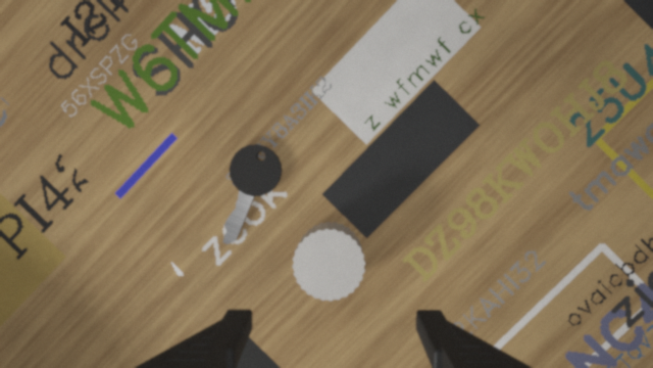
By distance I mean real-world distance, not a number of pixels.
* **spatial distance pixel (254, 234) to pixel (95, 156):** 3.1 inches
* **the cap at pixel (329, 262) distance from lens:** 6.9 inches
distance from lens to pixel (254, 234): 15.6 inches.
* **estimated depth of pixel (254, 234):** 15.6 inches
